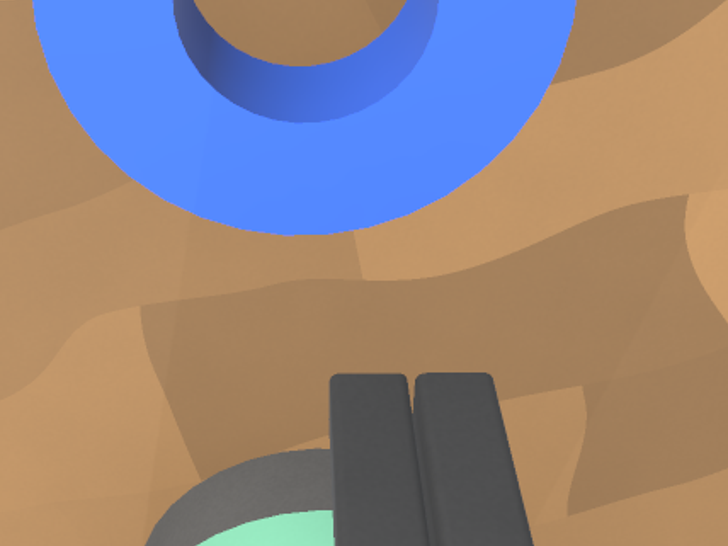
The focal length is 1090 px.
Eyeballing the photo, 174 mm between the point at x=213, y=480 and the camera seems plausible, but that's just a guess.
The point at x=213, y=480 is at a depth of 193 mm.
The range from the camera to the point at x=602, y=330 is 184 mm.
